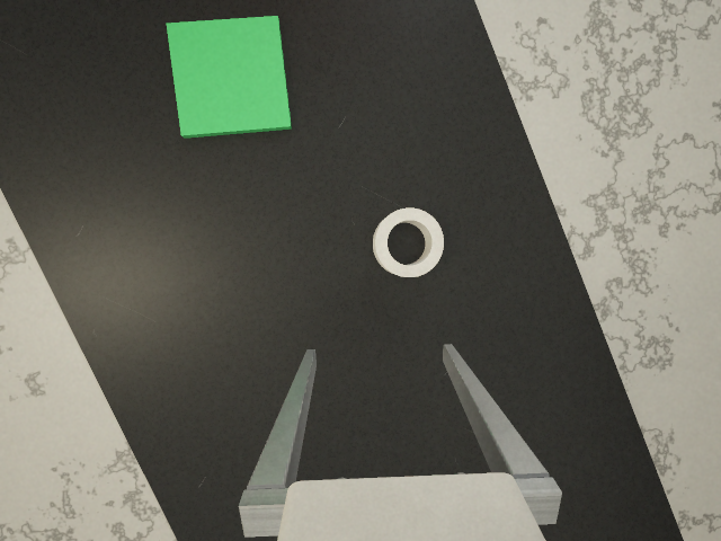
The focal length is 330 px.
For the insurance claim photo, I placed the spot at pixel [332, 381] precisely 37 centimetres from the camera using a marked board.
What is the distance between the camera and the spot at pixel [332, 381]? That's 37 centimetres.
